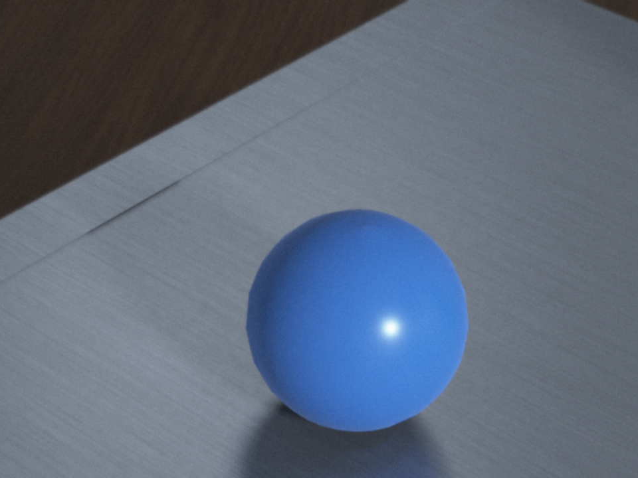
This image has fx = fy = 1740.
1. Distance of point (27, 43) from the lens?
Roughly 294.8 cm.
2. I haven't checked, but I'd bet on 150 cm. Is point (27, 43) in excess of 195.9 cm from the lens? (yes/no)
Yes.
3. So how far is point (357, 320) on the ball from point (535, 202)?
Roughly 11.4 cm.
